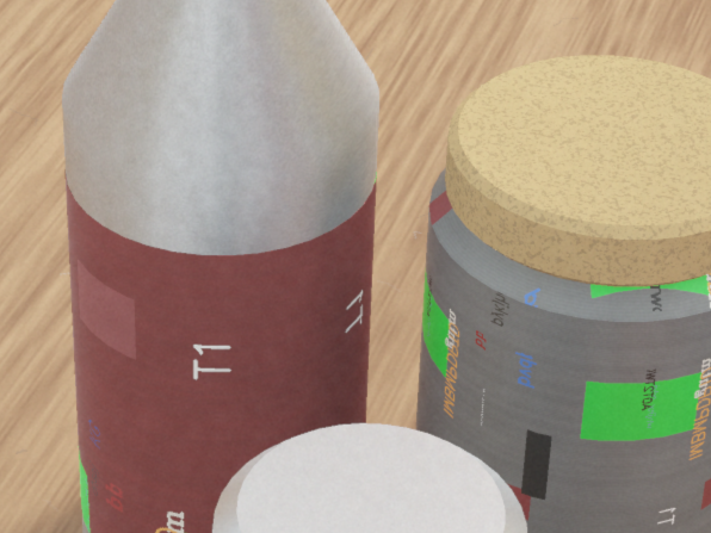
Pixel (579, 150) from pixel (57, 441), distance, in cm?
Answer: 18.9
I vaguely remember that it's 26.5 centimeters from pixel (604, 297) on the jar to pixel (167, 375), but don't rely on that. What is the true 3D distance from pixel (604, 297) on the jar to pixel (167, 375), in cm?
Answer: 9.9
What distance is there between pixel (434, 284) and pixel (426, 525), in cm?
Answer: 11.8
